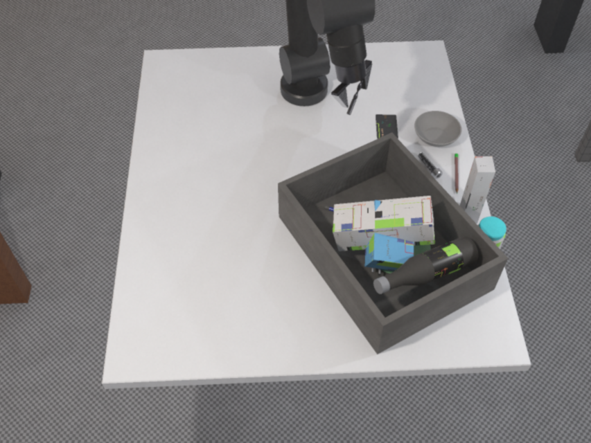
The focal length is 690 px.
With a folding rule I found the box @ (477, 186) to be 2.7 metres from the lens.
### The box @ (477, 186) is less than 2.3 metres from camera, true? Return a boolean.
false

